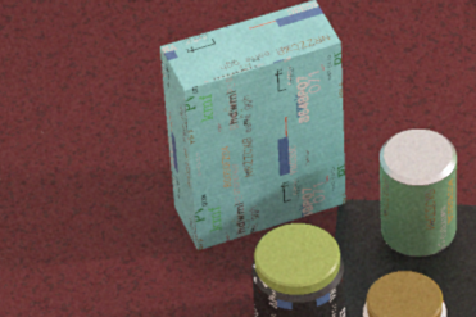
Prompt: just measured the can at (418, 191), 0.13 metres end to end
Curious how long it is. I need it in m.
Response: 0.13 metres

